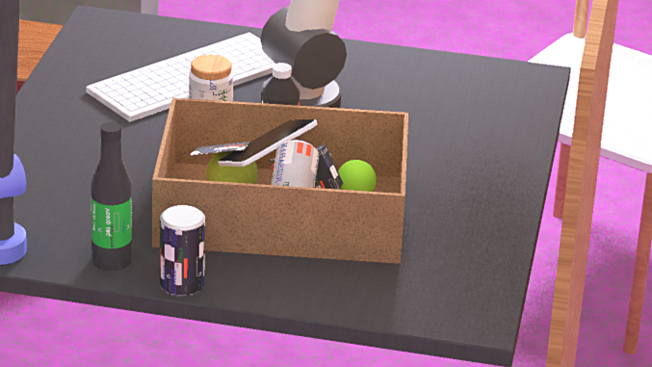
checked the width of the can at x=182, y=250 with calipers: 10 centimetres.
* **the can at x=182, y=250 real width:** 10 centimetres
